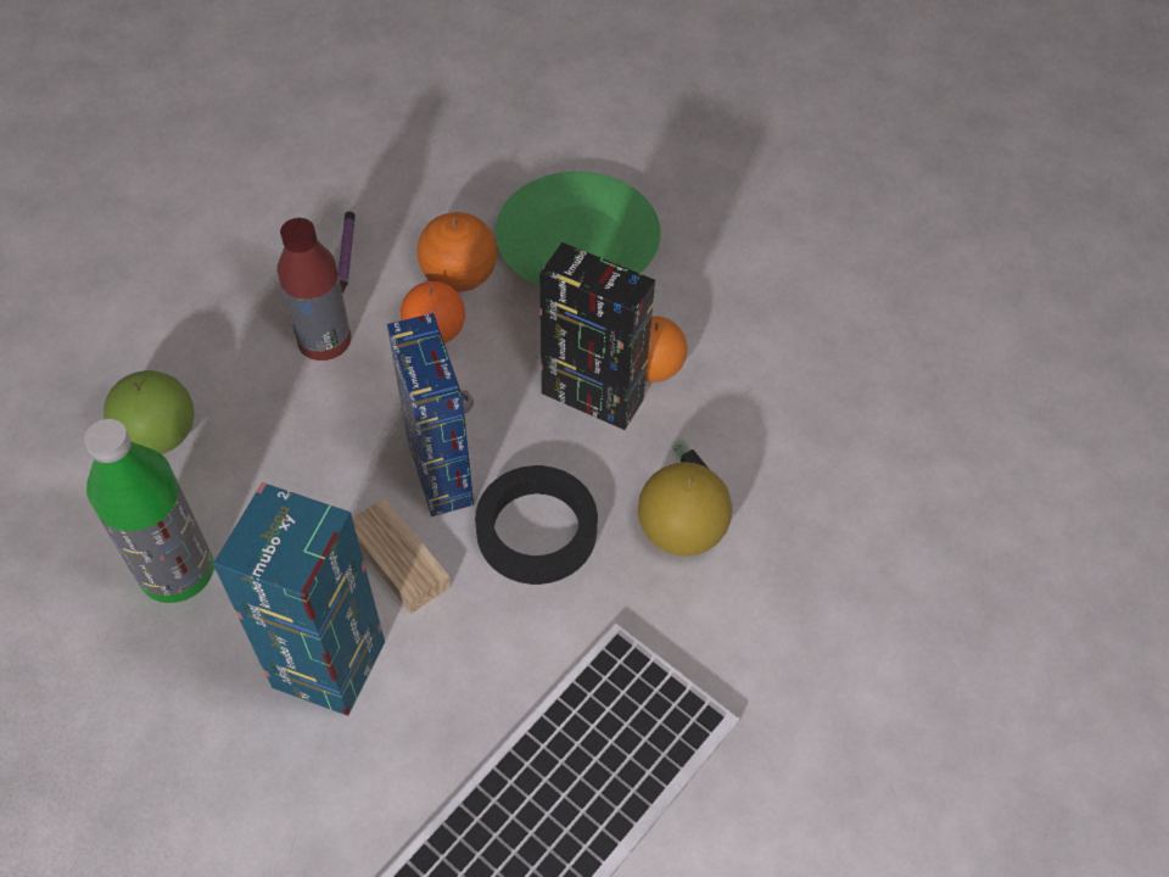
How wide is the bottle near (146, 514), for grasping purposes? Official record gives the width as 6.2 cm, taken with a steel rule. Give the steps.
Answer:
Actual span = 6.2 cm (as stated)
There's nothing to calculate: the width is 6.2 cm.
